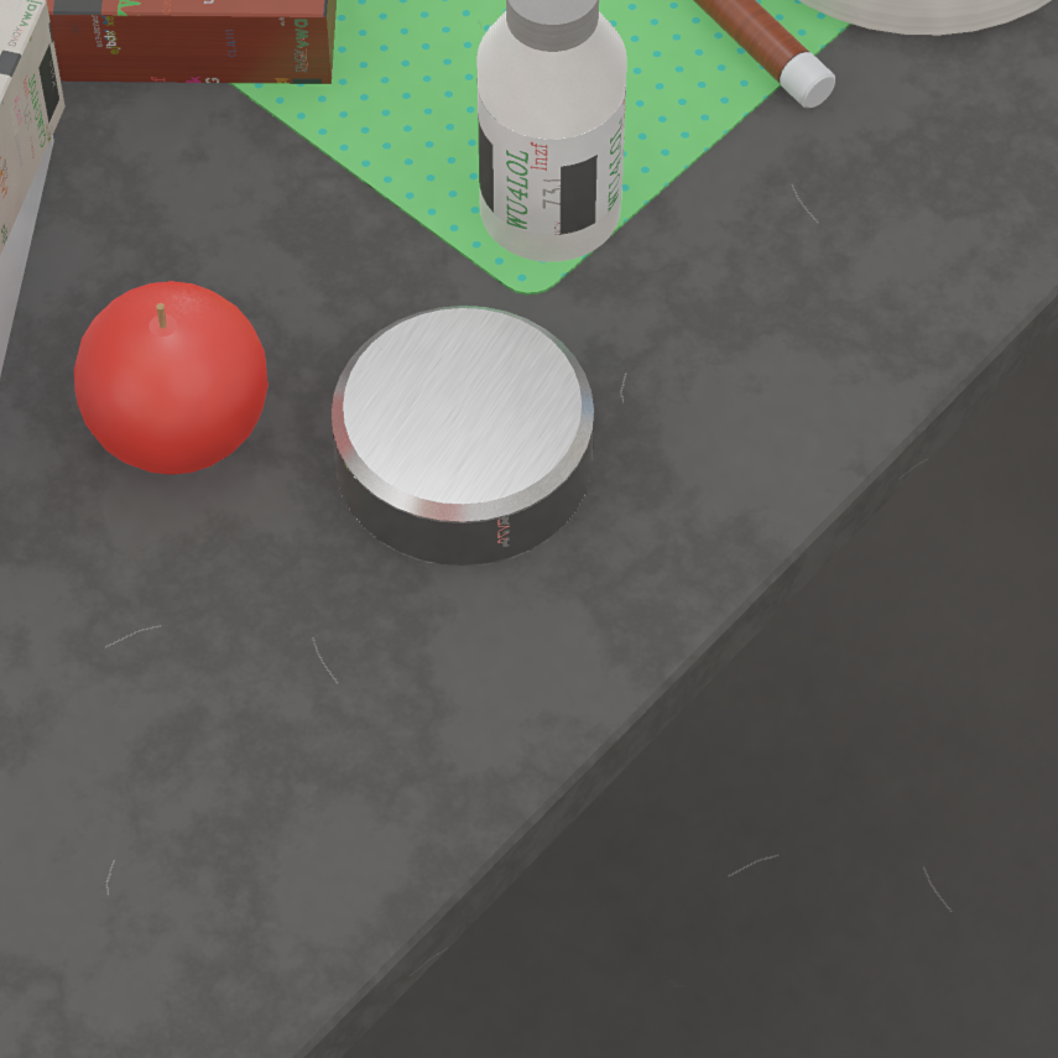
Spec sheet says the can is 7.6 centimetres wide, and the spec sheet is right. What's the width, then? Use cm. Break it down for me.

Physical span: about 7.6 cm (given)
Answer: 7.6 cm
